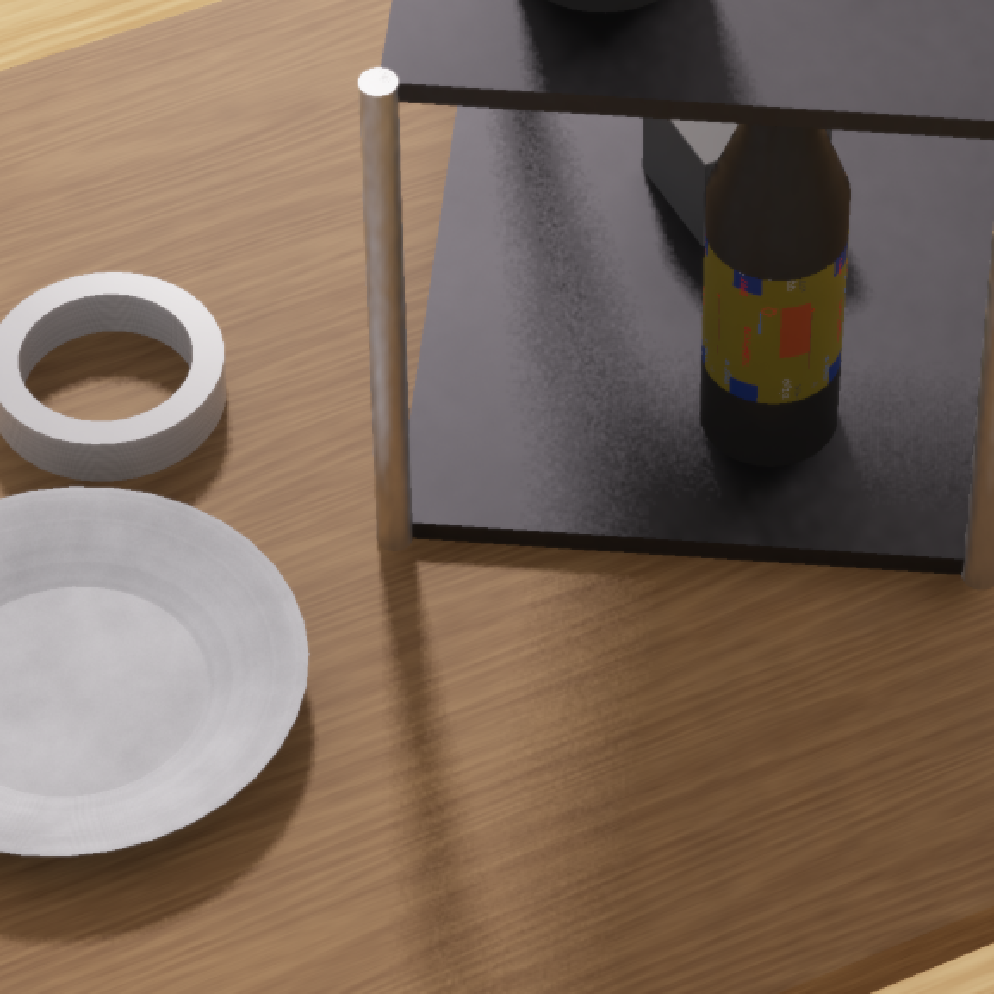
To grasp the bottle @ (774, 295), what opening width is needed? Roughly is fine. 6 centimeters.
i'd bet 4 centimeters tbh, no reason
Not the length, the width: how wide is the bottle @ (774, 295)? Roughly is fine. 6 centimeters.
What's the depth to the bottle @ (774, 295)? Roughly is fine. 206 centimeters.
